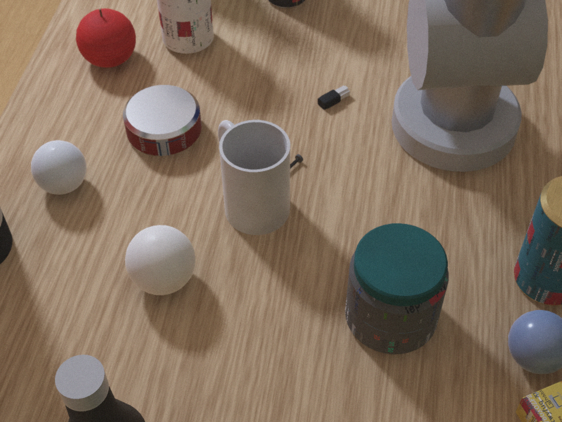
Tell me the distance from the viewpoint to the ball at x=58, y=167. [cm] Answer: 87.4
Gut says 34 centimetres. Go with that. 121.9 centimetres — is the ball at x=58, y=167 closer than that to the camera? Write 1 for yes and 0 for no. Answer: 1
